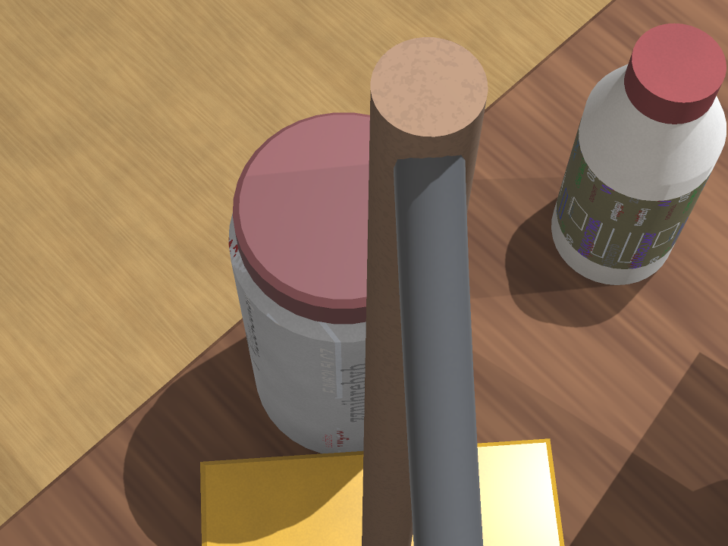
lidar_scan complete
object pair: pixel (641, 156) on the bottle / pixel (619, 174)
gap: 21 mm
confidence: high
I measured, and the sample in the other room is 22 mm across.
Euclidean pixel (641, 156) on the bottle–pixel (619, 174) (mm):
21
